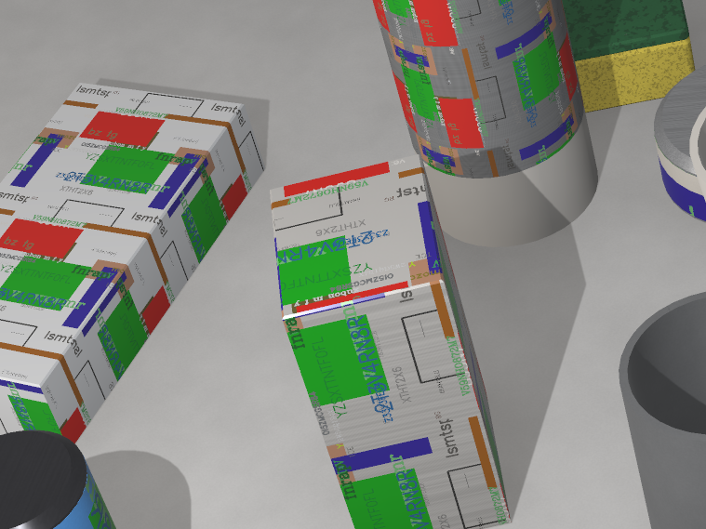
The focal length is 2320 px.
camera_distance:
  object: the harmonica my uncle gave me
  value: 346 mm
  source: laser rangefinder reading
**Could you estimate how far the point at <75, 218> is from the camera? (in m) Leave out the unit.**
1.022

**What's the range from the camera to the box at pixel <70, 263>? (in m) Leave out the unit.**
1

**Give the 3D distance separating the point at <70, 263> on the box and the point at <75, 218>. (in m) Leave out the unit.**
0.029

